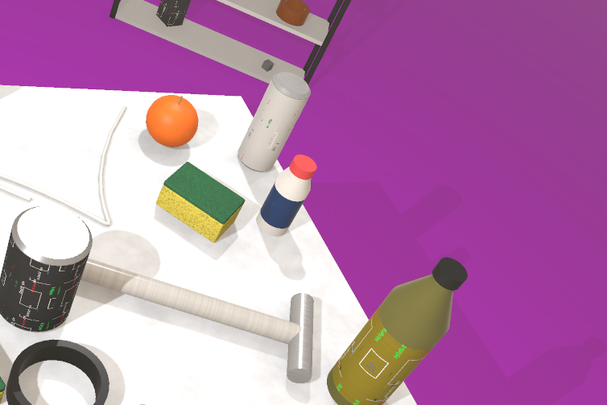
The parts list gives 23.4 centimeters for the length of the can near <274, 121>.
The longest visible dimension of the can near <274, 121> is 23.4 centimeters.
